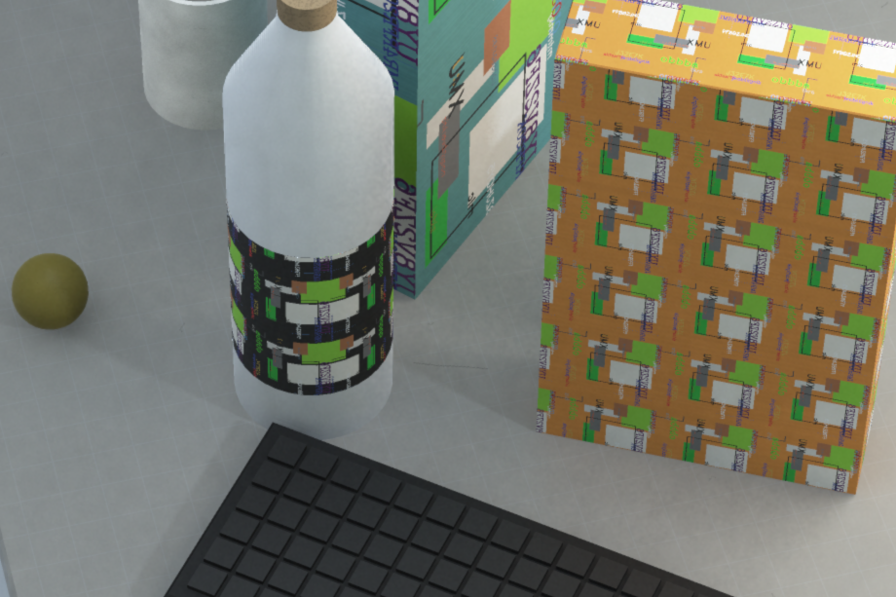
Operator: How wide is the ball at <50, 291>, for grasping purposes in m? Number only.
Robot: 0.04
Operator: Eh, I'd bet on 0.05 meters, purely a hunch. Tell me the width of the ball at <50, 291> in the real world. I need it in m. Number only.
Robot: 0.04
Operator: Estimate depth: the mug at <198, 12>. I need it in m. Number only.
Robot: 2.36
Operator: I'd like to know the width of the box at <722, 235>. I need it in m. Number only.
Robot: 0.18
